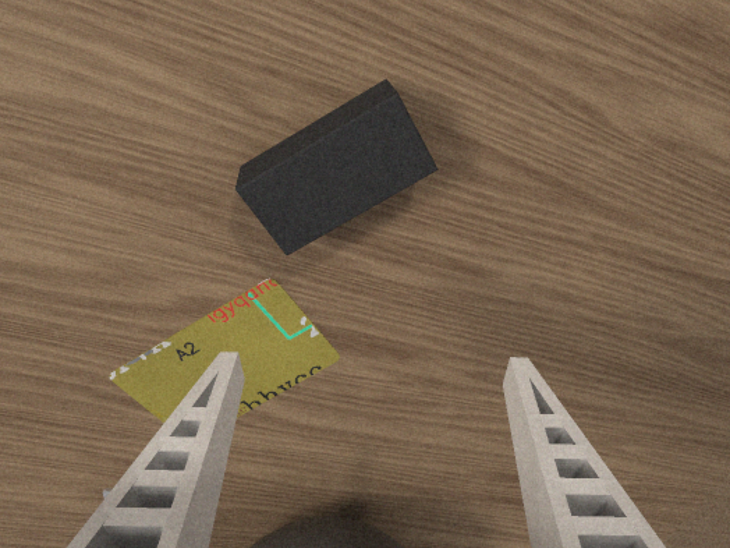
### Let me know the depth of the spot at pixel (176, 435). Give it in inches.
around 4.3in

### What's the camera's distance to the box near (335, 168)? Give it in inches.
around 6.6in

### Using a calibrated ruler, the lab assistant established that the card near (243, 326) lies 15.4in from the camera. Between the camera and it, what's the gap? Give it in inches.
15.4in

